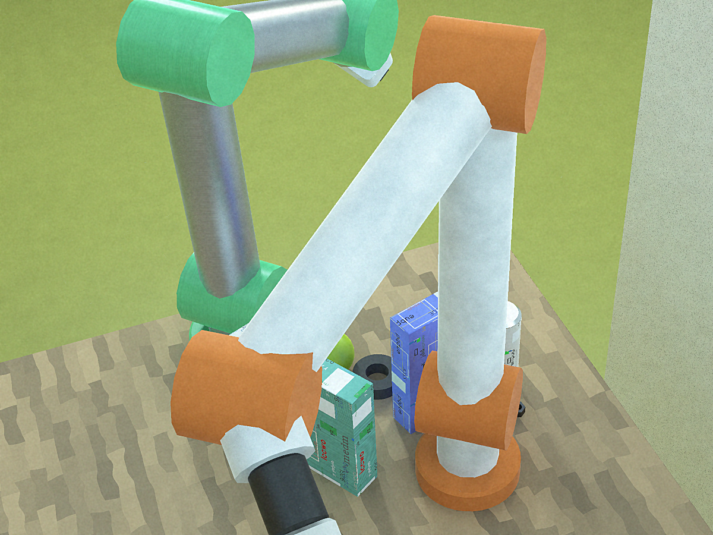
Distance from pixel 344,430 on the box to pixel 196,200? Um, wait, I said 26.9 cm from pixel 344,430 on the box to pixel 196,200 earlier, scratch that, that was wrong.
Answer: About 33.4 cm apart.
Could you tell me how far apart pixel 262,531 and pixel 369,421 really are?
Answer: It's about 19.2 cm.
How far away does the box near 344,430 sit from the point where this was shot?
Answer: Approximately 152.1 cm.
